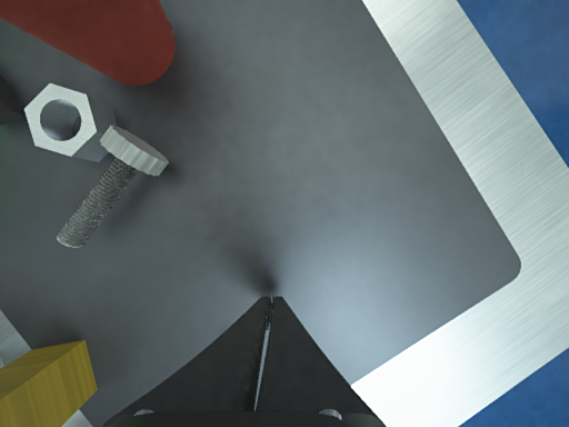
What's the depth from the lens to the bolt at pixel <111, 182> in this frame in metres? 0.11 metres, roughly.
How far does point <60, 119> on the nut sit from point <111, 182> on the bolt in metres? They're about 0.051 metres apart.
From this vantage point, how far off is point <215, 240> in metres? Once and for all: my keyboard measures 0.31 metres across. Looks like 0.131 metres.
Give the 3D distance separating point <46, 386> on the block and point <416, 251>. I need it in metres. 0.213 metres or so.
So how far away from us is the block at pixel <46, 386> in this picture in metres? It's about 0.11 metres away.
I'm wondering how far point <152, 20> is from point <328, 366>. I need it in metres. Looks like 0.157 metres.
